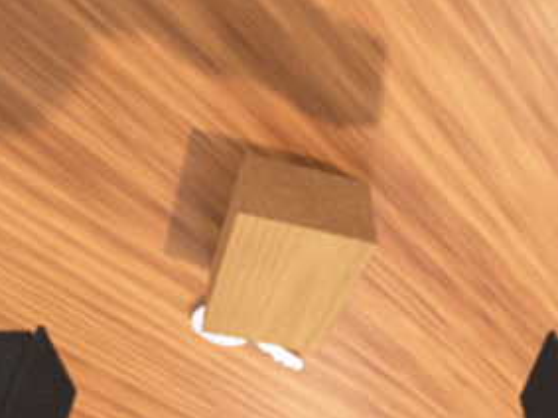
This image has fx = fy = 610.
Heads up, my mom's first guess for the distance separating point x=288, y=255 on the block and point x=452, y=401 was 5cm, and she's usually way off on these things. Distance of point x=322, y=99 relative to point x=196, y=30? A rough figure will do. 3cm.
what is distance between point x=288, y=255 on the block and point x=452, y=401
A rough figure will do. 13cm.
